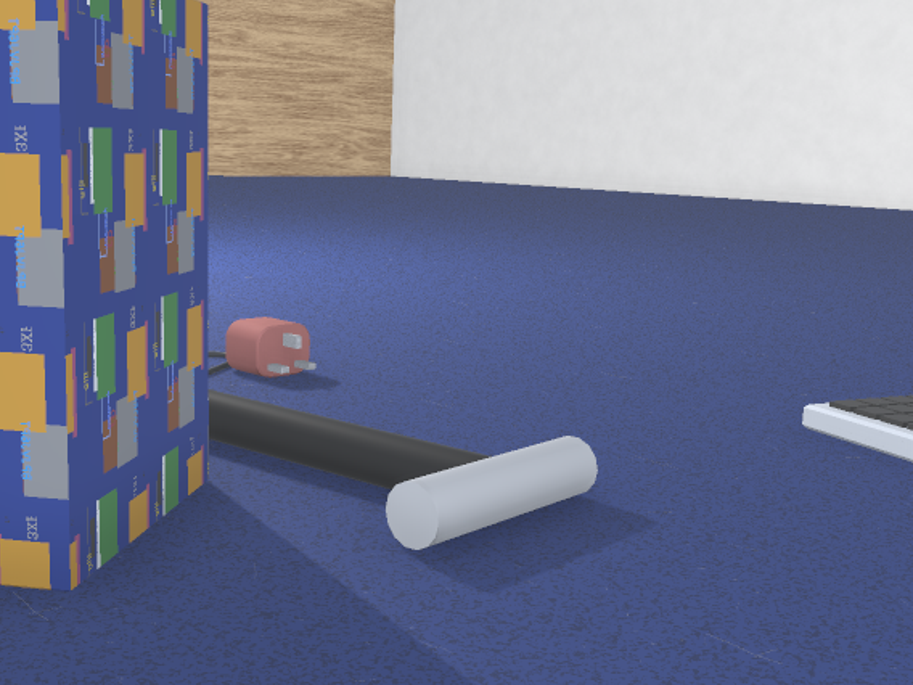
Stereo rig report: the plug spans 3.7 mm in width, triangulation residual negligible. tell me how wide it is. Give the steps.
3.7 mm can't be right, so I'll go by the picture.
Distance from the camera ≈ 80.0 cm
Edge pixels: (270, 319), (270, 377)
Size in the image = 377 − 319 = 58 px
Focal length ≈ 1240 px
True size = distance from the camera × size in the image ÷ focal length = 80.0 × 58 ÷ 1240 = 3.7 cm
